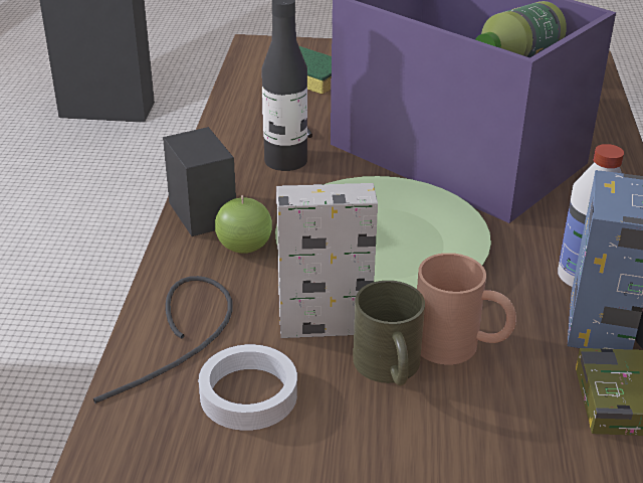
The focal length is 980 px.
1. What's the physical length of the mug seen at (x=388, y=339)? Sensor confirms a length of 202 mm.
202 mm
